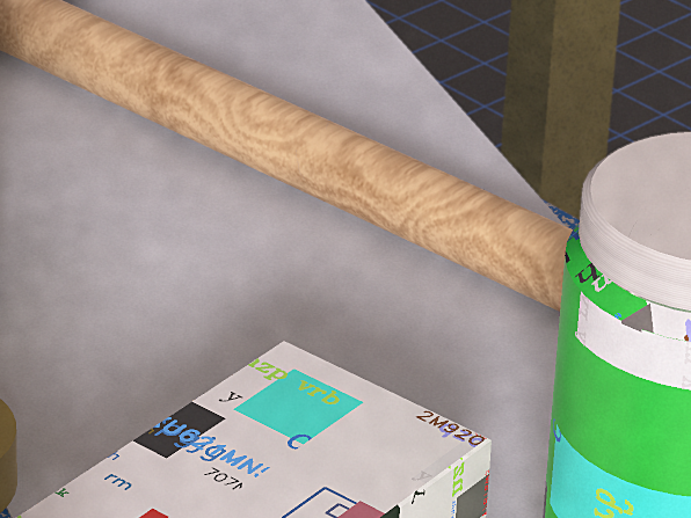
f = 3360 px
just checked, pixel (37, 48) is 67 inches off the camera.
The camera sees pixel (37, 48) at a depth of 67 inches.
